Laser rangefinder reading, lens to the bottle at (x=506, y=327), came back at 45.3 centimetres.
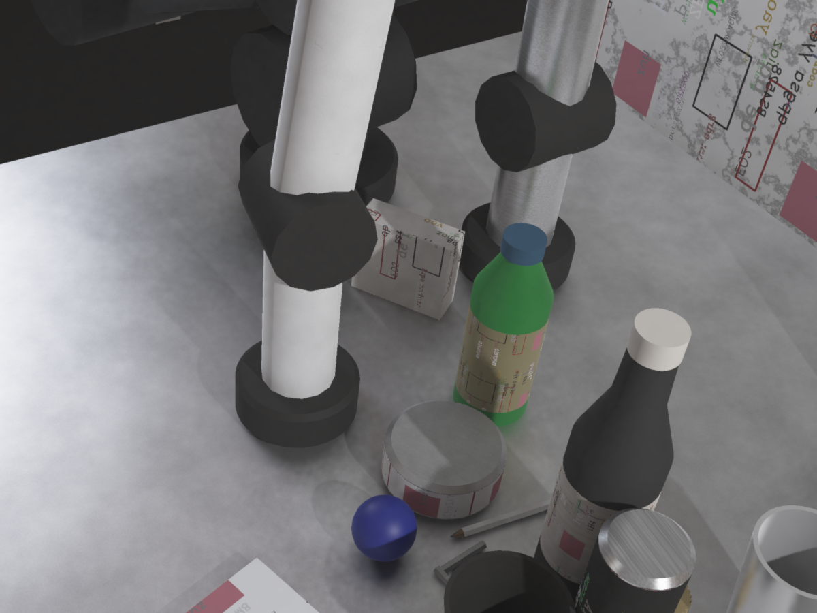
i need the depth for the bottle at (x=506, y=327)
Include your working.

Depth = 45.3 cm (given)
So the depth is 45.3 cm.
